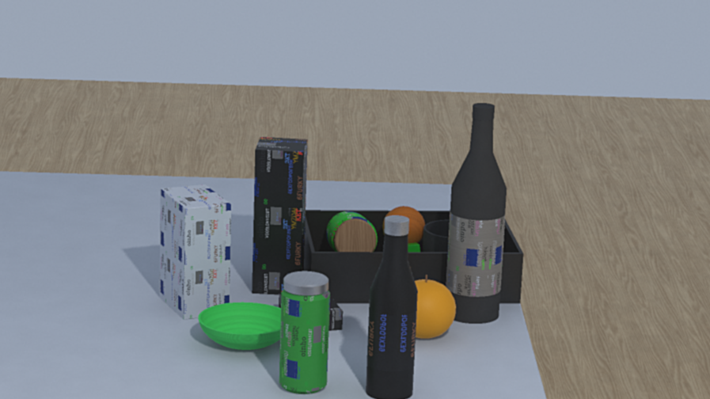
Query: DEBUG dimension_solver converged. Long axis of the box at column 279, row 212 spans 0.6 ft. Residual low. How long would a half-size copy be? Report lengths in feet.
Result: It works out to 0.3 ft.
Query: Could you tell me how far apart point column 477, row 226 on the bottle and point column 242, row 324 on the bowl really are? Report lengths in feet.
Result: 0.9 ft
